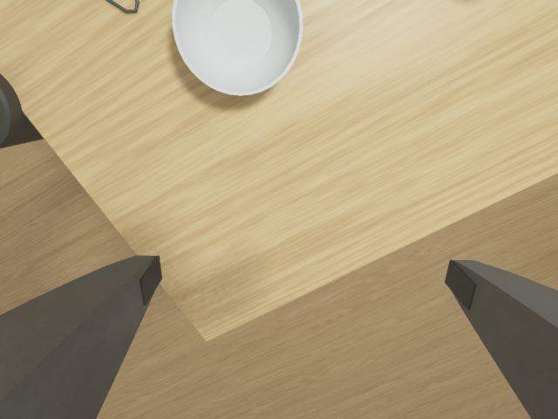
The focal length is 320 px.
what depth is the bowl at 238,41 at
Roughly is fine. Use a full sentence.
The distance between the lens and the bowl at 238,41 is 0.32 metres.
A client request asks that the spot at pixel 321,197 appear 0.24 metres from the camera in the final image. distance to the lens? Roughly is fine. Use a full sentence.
Seen from the camera, the spot at pixel 321,197 lies at a depth of 0.38 metres.
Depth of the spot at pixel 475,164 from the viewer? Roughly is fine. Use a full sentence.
The distance between the lens and the spot at pixel 475,164 is 0.37 metres.
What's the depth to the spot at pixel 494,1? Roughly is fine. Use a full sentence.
The camera depth at the spot at pixel 494,1 is 0.32 metres.
